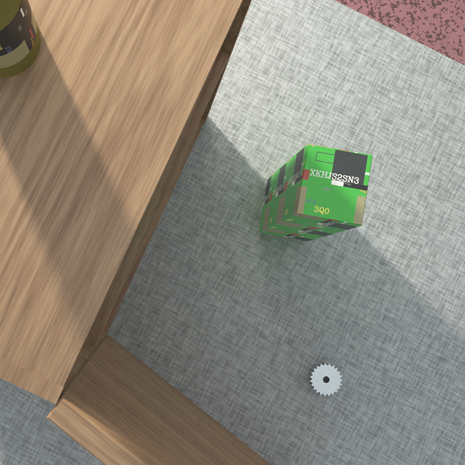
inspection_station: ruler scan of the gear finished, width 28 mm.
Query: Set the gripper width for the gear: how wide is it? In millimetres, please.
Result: 28 mm
